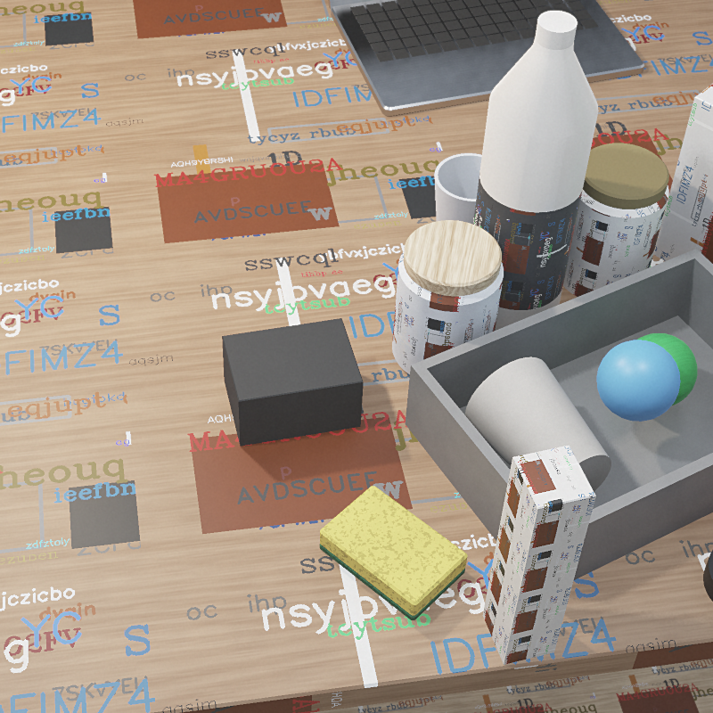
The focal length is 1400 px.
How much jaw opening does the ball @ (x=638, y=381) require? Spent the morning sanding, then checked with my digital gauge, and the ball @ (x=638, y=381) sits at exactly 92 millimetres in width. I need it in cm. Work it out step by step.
Physical span = 9.2 cm (as stated)
There's nothing to calculate: the width is 9.2 cm.
